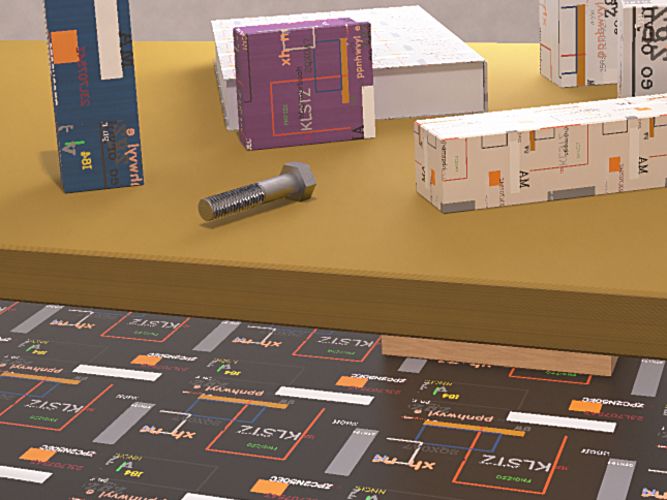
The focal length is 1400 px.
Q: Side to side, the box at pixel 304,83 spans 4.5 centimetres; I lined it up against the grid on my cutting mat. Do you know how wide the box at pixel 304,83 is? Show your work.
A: Actual size = 4.5 cm (from the question)
Answer: 4.5 cm
